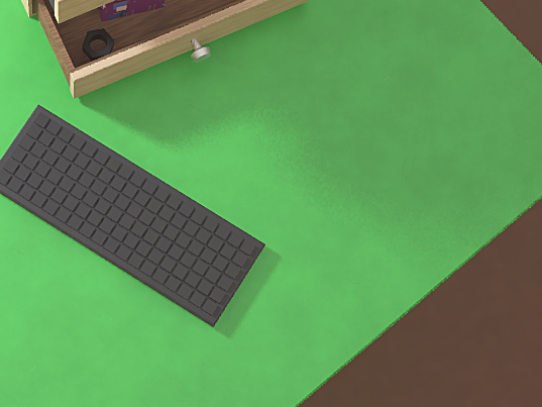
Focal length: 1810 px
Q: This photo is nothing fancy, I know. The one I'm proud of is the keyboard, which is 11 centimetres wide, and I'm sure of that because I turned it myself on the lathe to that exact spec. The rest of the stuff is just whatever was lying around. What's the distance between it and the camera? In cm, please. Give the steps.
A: Physical size ~ 11.0 cm (from the question)
Endpoints: (99, 254), (150, 173)
Size in the image = sqrt((150 - 99)**2 + (254 - 173)**2) = 96 px
Depth = focal length * physical size / size in the image = 1810 * 11.0 / 96 = 207.4 cm
